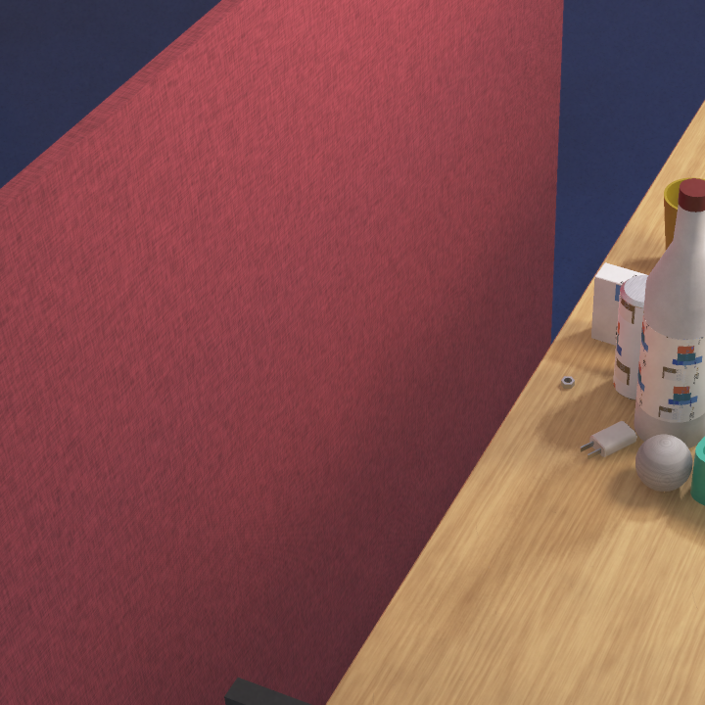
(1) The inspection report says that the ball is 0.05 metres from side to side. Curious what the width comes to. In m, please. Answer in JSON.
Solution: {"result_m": 0.05}
